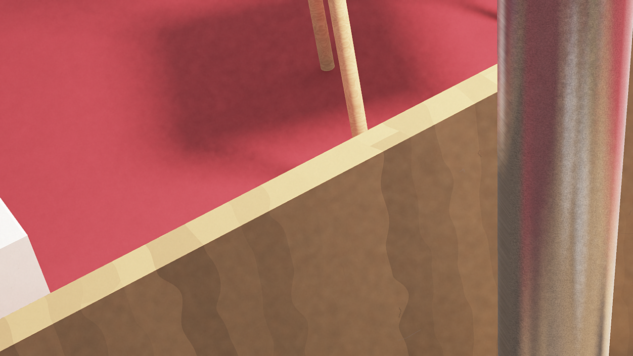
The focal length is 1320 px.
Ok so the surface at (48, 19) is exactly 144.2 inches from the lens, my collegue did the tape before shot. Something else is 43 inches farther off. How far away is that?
187.2 inches
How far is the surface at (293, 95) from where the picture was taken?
125.7 inches
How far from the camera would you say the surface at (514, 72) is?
23.4 inches
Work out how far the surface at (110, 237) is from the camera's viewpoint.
113.6 inches
